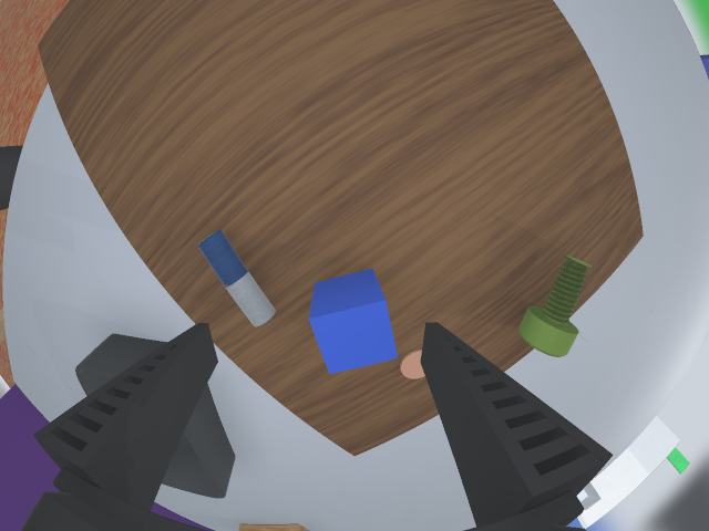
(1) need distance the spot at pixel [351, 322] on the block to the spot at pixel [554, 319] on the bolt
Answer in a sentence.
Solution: It's about 121 millimeters.
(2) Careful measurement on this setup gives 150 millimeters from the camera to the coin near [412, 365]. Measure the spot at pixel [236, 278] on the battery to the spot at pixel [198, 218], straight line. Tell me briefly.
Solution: 36 millimeters
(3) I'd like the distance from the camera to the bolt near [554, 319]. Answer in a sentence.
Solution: The camera is 124 millimeters from the bolt near [554, 319].
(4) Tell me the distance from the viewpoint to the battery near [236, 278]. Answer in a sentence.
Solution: The camera is 115 millimeters from the battery near [236, 278].
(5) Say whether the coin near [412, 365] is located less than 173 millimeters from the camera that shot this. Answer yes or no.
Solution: yes
